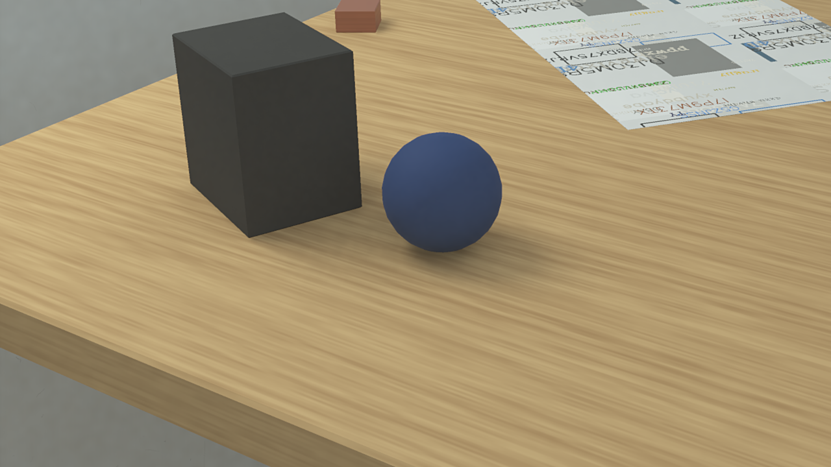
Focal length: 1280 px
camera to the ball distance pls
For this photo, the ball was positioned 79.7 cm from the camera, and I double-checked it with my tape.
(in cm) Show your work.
Depth ≈ 79.7 cm, as given
So the depth is 79.7 cm.
